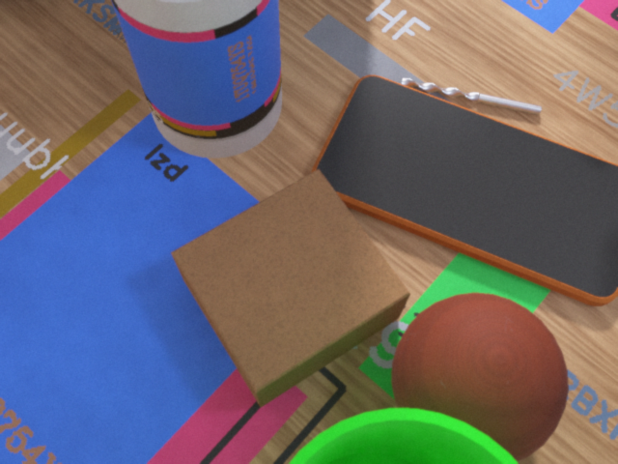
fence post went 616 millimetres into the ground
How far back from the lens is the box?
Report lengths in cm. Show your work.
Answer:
True span ≈ 6.9 cm
Edges: (215, 330), (368, 237)
Span in pixels = √((368 - 215)² + (330 - 237)²) = 179 px
Focal length ≈ 680 px
Distance from the camera = focal length · true span / span in pixels = 680 · 6.9 / 179 = 26.2 cm
